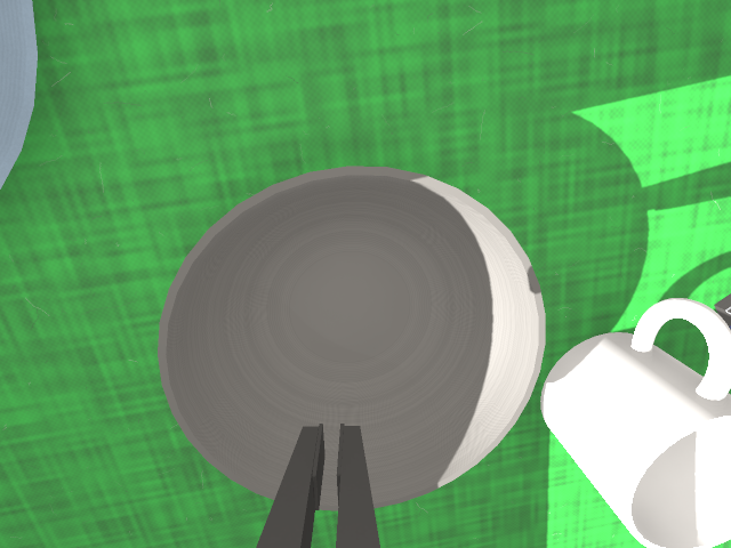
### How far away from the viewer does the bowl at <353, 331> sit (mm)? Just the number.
227

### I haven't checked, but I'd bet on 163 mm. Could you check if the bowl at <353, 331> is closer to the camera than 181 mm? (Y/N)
N

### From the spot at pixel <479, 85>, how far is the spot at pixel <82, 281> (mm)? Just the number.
209

